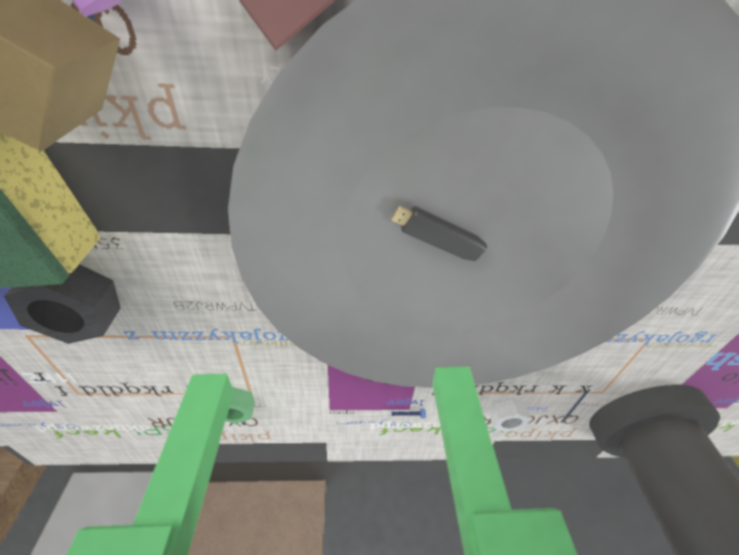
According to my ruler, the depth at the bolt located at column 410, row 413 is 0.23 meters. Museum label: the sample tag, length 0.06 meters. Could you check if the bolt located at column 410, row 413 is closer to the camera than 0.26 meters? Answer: yes
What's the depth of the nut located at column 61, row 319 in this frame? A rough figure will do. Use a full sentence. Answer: The camera is separated from the nut located at column 61, row 319 by 0.15 meters.
